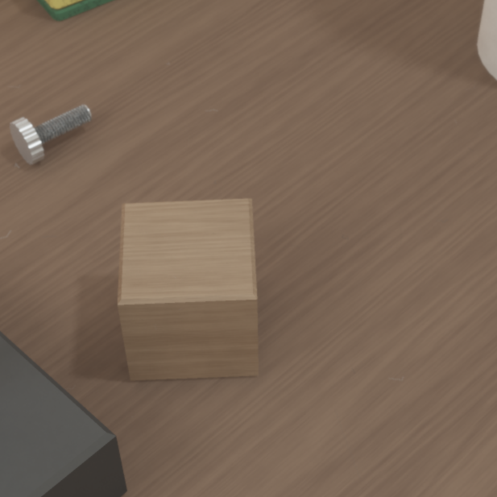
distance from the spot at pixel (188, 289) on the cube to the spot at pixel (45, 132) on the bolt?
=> Around 5.3 inches.
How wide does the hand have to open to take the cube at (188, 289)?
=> Around 1.8 inches.
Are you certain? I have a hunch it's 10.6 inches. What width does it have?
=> Around 1.8 inches.
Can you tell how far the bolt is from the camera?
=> Around 18.6 inches.
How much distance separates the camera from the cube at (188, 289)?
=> Around 14.7 inches.
